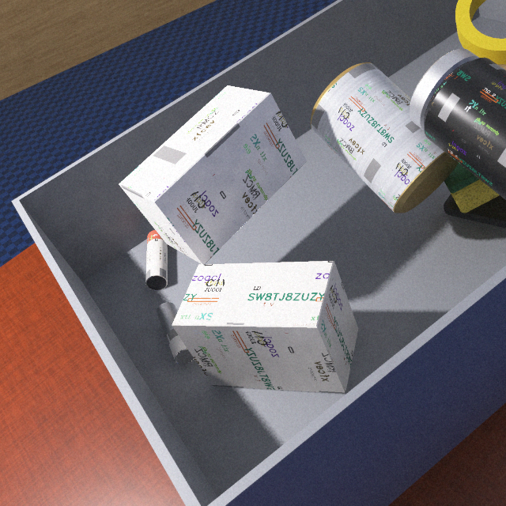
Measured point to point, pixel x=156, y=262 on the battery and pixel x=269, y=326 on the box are 22.4 cm apart.
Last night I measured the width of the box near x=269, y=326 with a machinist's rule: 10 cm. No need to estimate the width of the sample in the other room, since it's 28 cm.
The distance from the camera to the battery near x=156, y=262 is 60.8 cm.
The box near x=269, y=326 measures 10 cm across.
